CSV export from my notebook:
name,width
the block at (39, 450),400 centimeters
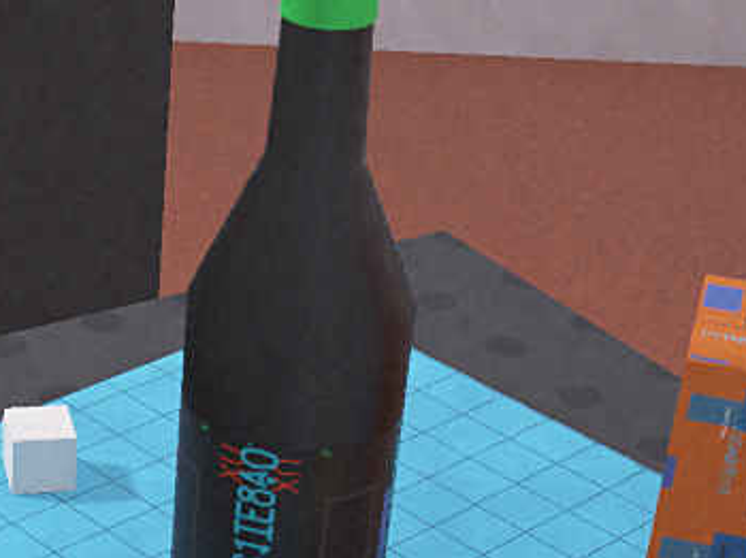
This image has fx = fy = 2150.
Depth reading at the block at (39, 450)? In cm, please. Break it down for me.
400 centimeters can't be right, so I'll go by the picture.
Physical size ~ 3.1 cm
Edge pixels: (5, 449), (75, 449)
Size in pixels = 75 - 5 = 70 px
Depth = focal length * physical size / size in pixels = 2150 * 3.1 / 70 = 95.2 cm
